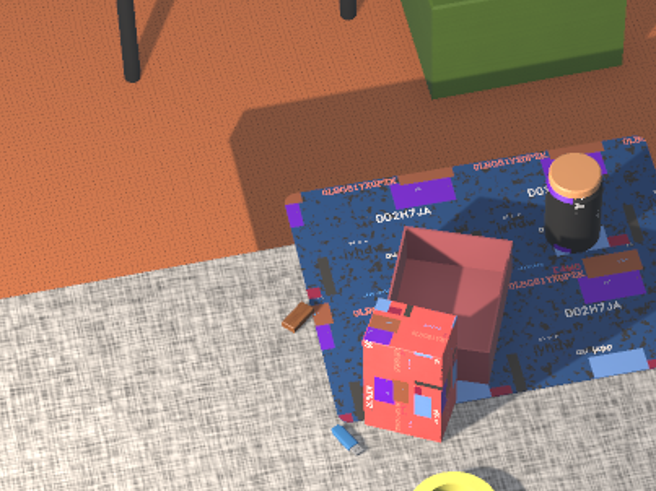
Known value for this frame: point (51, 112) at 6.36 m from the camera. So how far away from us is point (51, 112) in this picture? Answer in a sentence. It's 6.36 m.
